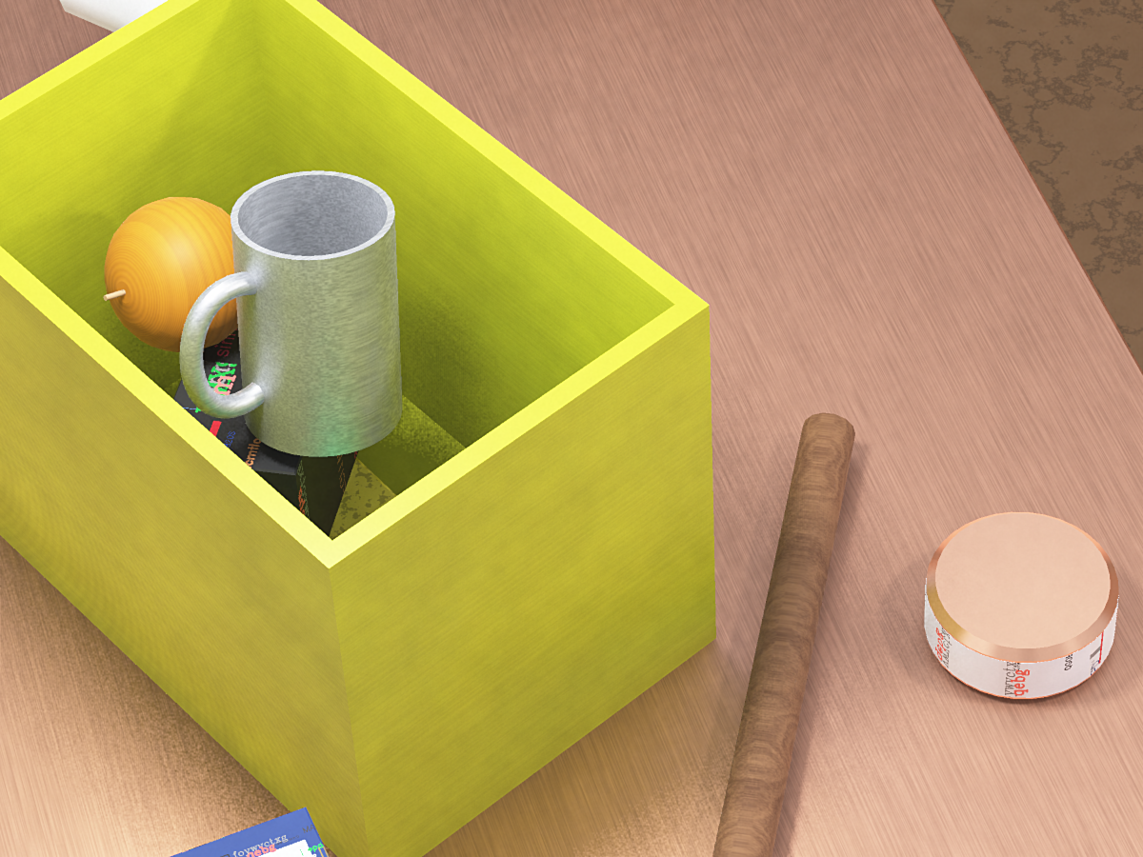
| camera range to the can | 1.68 m. |
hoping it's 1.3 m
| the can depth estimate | 1.68 m. |
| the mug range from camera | 1.6 m. |
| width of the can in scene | 0.08 m. |
